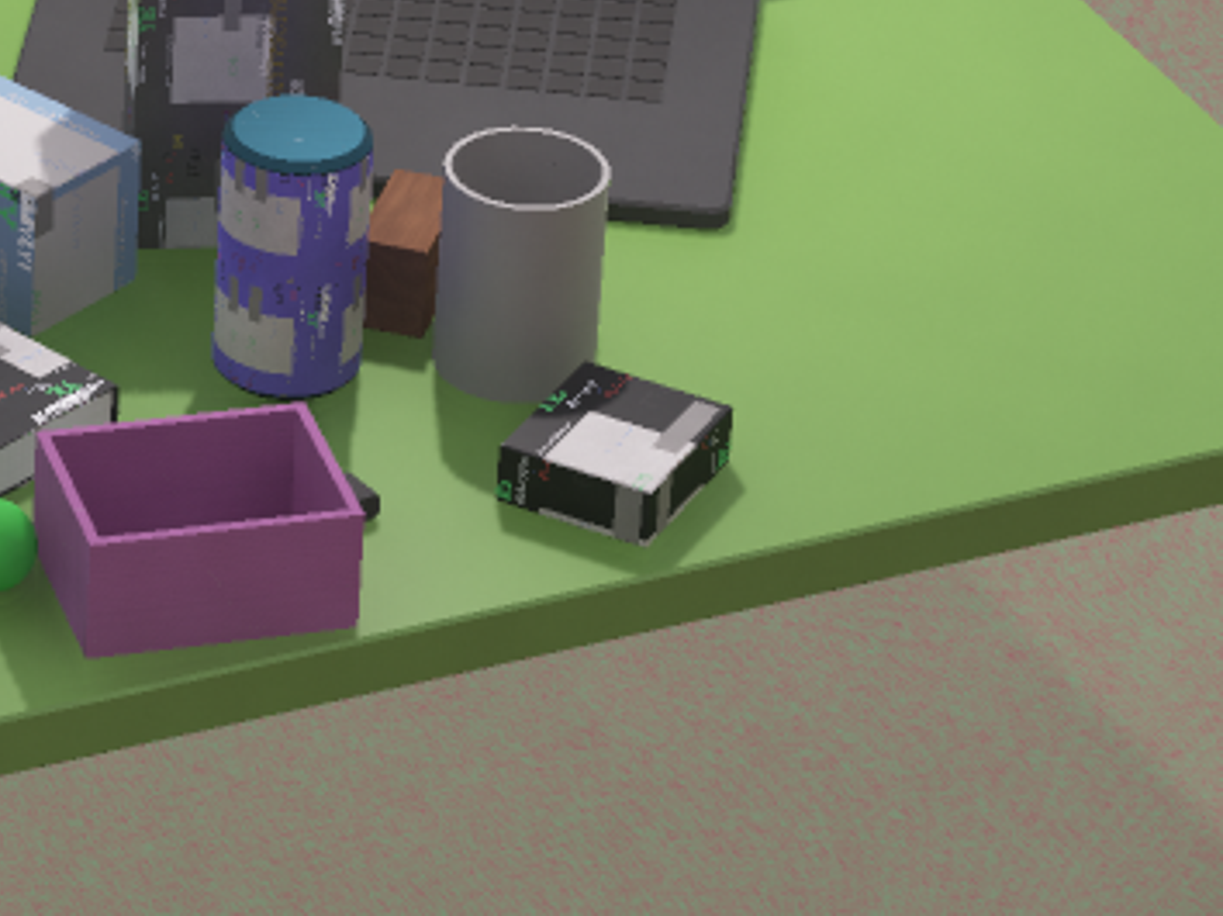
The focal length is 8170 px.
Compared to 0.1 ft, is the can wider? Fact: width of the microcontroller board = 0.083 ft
yes
